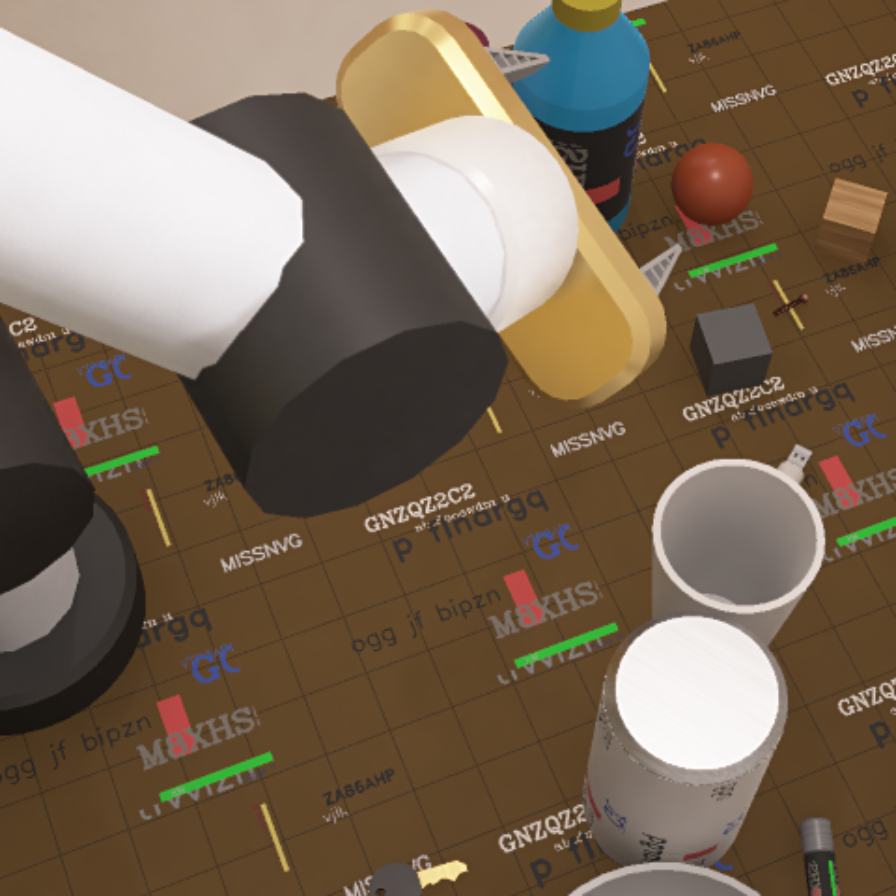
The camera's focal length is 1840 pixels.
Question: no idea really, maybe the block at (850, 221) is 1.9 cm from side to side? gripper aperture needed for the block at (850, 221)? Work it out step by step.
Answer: Depth ≈ 88.0 cm
Edge pixels: (826, 214), (876, 229)
Span in the image = √((876 − 826)² + (229 − 214)²) = 52 px
True span = depth × span in the image ÷ focal length = 88.0 × 52 ÷ 1840 = 2.5 cm
